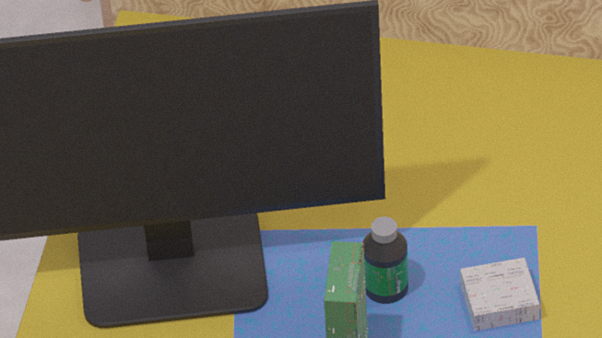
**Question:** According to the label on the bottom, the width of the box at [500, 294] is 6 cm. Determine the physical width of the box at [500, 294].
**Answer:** 6 cm

